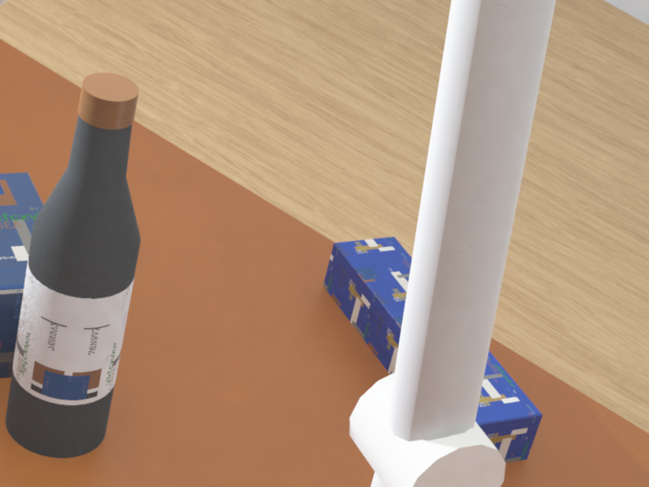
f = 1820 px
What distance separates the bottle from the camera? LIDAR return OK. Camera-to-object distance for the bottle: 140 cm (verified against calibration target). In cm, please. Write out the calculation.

Depth ≈ 140.0 cm (as stated)
There's nothing to calculate: the depth is 140.0 cm.
